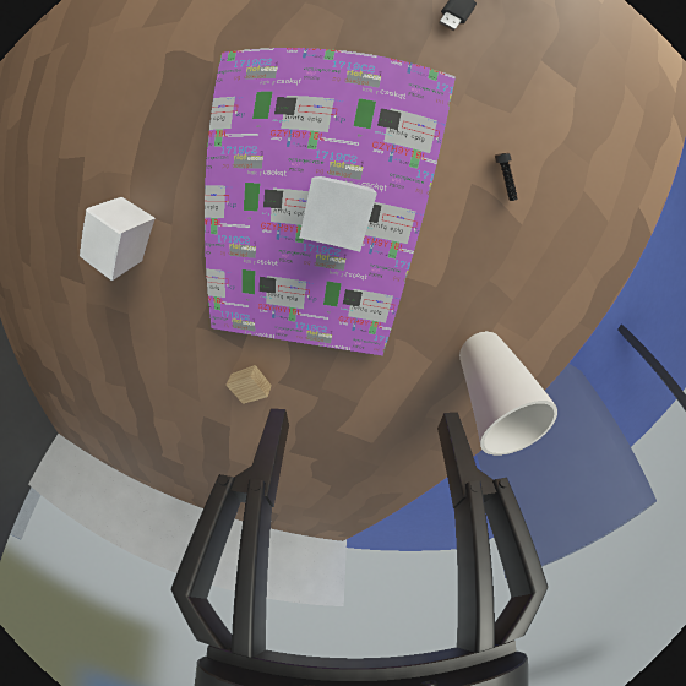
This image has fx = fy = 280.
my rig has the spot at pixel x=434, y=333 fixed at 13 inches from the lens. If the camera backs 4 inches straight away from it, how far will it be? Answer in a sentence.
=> Going by the figure you gave, it's 17 inches.
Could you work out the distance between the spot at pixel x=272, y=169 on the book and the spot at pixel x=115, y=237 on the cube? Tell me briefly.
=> 6.9 inches
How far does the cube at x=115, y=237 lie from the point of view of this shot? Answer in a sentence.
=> It's 7.8 inches away.
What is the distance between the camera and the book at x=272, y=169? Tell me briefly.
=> 8.4 inches.
